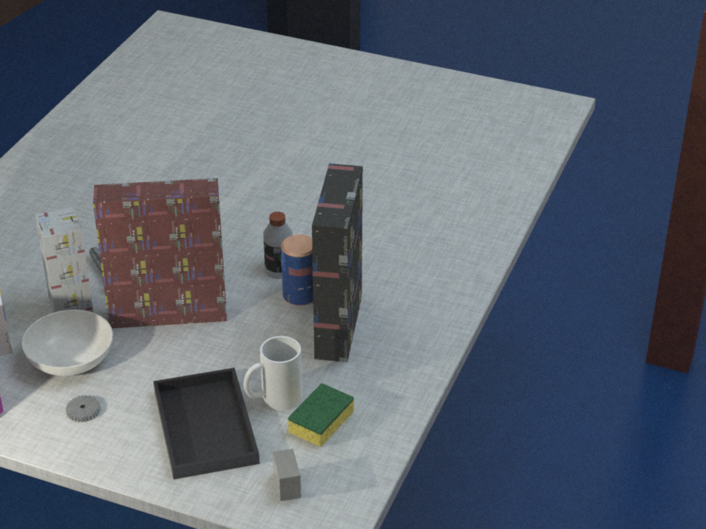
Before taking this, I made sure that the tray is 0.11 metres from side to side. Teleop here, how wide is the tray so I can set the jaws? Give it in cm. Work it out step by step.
Actual size ~ 11.0 cm (given)
So the width is 11.0 cm.
